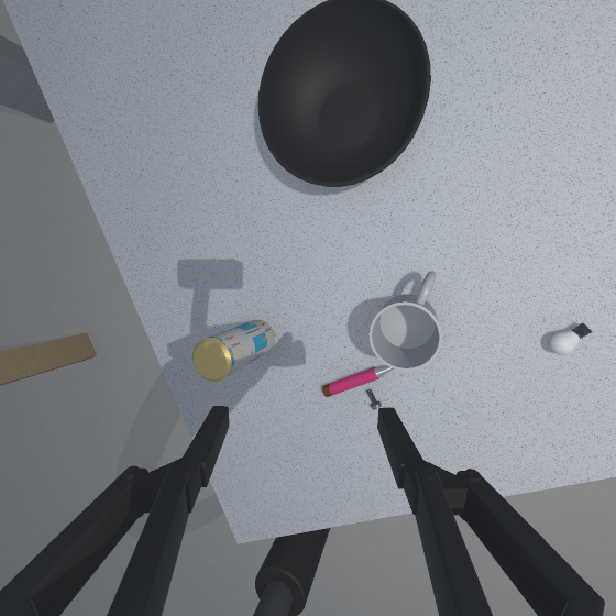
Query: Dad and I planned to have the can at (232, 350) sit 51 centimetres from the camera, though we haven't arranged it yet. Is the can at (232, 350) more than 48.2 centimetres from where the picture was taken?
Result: no
